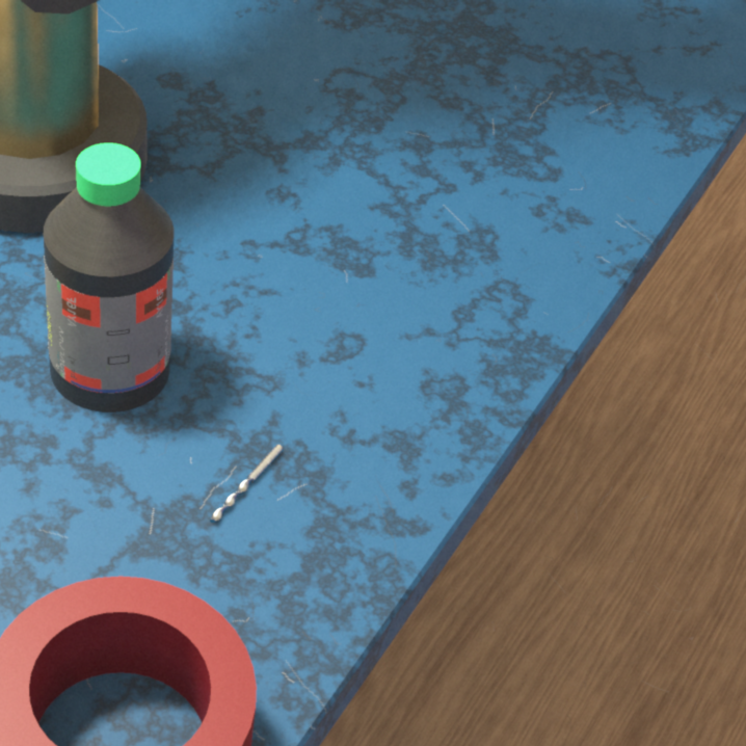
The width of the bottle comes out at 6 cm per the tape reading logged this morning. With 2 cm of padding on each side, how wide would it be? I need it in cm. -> 10
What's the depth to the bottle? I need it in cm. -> 77
